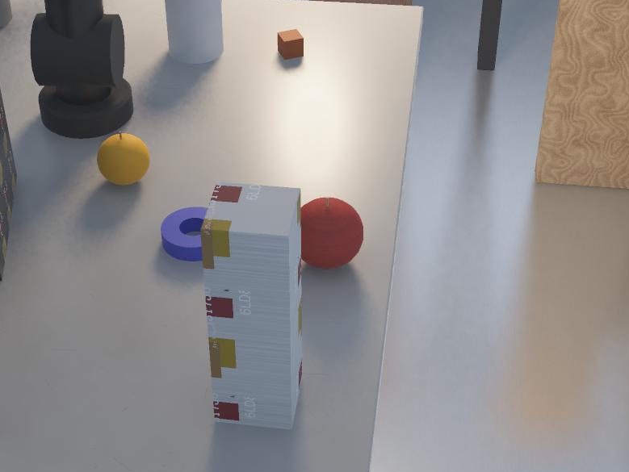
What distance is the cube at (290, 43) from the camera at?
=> About 1.562 m
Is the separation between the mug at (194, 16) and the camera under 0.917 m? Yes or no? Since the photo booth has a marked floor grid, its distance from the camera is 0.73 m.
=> Yes
